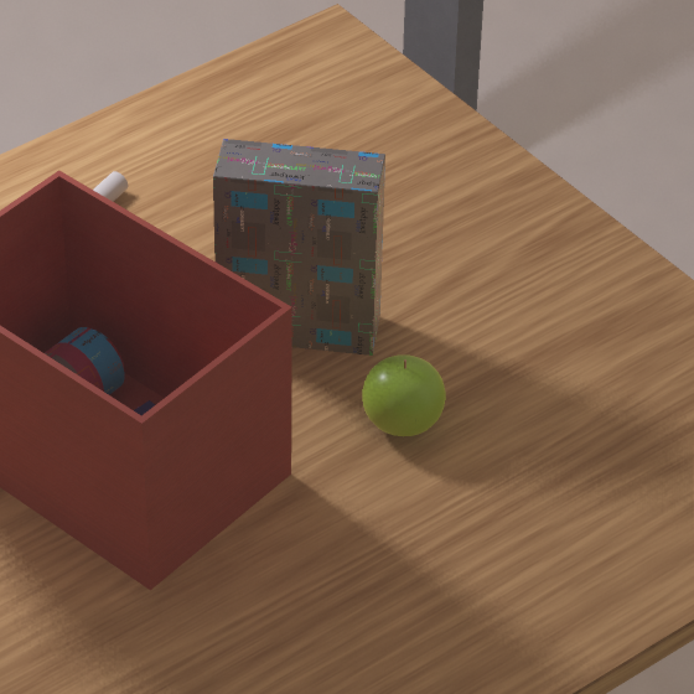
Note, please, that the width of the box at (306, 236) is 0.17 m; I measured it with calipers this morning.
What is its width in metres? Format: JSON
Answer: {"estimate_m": 0.17}
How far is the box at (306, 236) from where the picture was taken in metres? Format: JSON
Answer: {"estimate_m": 2.64}
